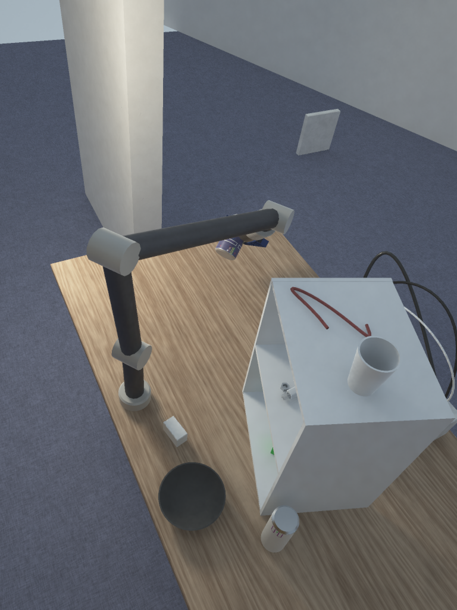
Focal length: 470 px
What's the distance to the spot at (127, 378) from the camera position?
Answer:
107.6 cm.
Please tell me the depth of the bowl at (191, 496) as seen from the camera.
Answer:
103.2 cm.
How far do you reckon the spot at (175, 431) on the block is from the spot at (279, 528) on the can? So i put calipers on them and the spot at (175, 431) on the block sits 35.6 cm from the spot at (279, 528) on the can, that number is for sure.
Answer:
35.6 cm.
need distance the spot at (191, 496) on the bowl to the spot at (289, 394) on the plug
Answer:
34.5 cm.
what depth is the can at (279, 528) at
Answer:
96.5 cm.
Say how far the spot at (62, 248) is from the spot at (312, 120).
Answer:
212.7 cm.
